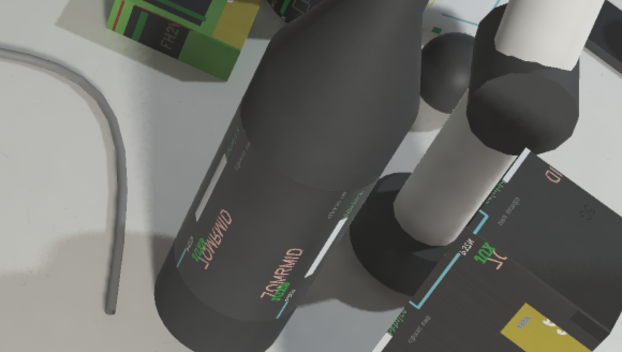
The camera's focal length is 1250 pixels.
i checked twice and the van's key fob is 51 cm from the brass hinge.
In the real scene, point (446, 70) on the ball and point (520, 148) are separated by 19 cm, point to point.
